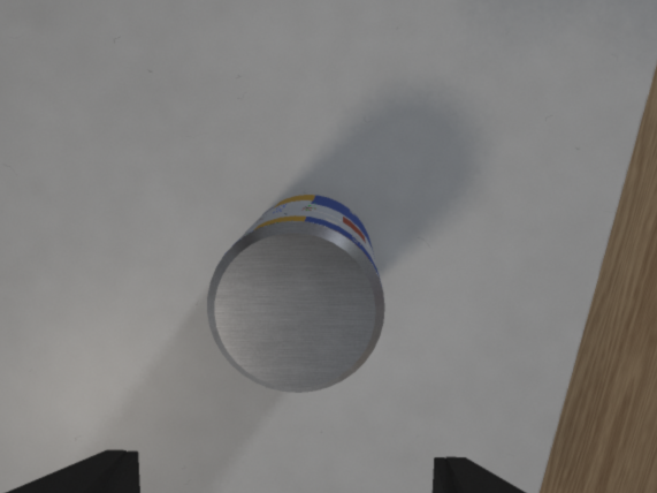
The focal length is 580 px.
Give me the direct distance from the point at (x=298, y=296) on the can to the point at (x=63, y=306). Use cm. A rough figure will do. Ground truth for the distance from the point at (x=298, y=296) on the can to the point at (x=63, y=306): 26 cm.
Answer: 26 cm.
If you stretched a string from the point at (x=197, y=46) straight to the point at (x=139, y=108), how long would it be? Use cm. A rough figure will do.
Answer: 7 cm.
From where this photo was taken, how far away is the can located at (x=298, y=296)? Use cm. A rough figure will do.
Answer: 32 cm.
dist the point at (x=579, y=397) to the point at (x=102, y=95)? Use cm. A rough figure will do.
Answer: 146 cm.
